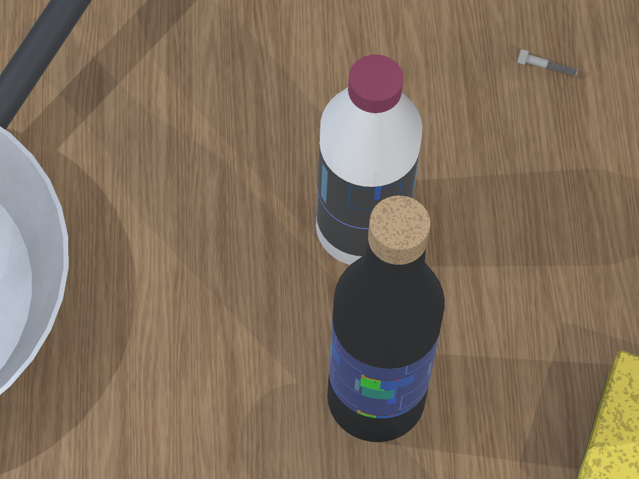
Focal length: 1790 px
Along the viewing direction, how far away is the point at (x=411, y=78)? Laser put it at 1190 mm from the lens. 1190 mm
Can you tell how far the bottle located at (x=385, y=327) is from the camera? about 938 mm
